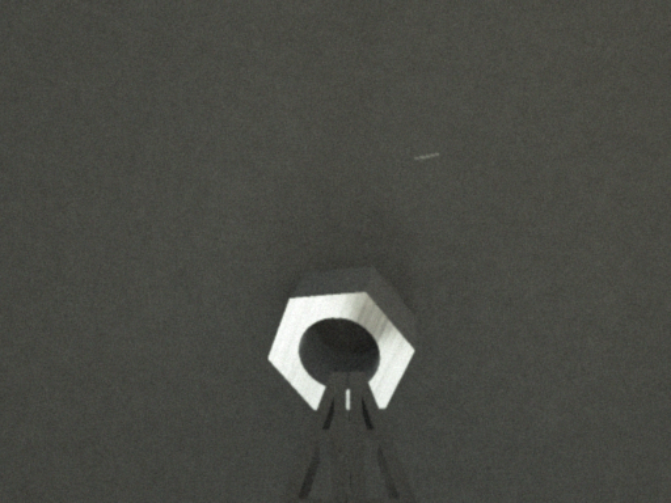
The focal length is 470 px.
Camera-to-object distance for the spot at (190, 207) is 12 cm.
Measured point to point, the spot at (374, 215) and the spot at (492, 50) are 4 cm apart.
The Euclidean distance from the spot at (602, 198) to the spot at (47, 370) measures 16 cm.
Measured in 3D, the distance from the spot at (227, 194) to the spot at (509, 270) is 7 cm.
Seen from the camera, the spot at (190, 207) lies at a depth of 12 cm.
